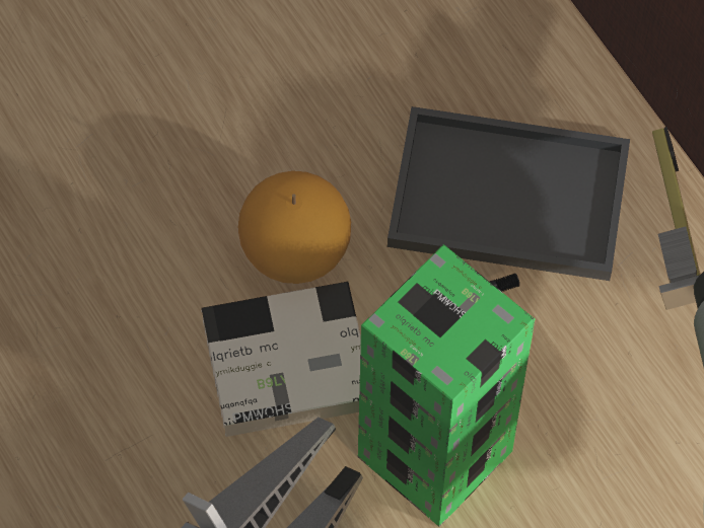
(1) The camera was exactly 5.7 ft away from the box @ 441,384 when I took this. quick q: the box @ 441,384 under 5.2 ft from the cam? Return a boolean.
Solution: false
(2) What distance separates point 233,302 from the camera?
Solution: 6.6 ft
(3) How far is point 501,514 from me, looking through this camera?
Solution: 6.4 ft
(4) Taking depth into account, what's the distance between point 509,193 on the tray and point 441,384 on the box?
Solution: 1.2 ft
